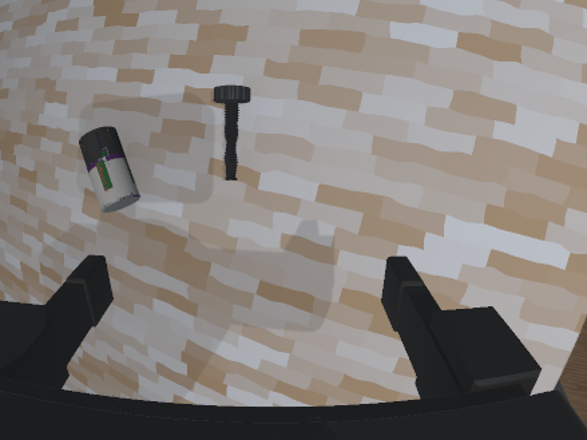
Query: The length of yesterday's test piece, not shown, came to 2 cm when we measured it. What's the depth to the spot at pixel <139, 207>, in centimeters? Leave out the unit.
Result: 30
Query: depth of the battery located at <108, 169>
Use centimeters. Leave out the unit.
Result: 27.1
